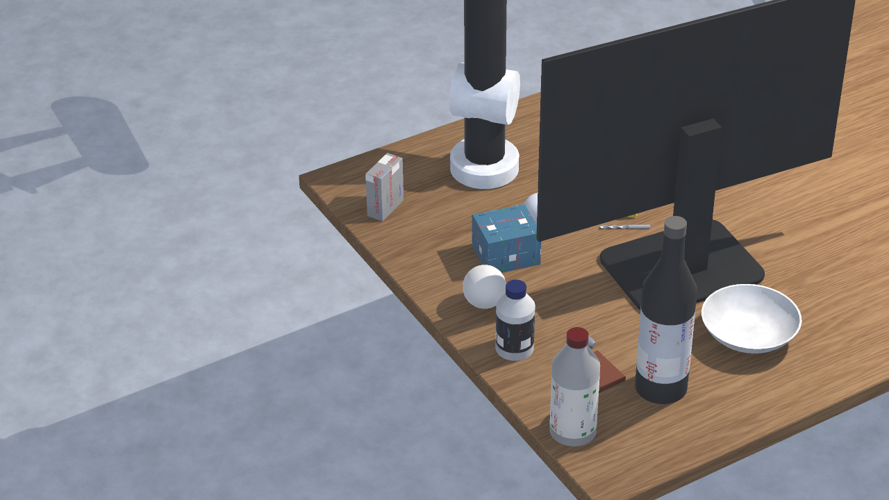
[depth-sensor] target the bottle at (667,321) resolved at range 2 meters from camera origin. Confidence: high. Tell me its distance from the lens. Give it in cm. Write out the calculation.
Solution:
Distance = 200.0 cm (given)
There's nothing to calculate: the depth is 200.0 cm.
